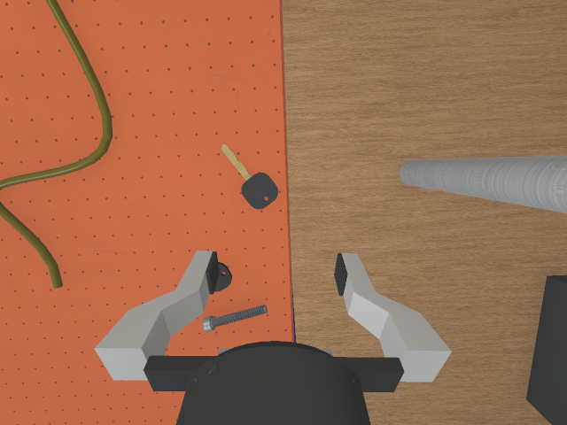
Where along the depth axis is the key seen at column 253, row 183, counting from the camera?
20.6 centimeters
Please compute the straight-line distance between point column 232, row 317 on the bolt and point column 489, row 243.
109.3 centimeters
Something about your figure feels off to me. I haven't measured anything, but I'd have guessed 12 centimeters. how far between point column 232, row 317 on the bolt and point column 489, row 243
109.3 centimeters
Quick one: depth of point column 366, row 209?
93 centimeters
